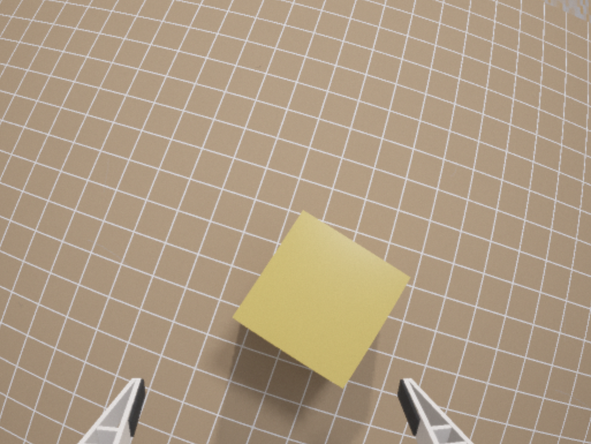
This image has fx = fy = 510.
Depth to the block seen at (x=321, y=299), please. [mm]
211
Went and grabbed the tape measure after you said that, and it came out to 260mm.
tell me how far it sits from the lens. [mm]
260
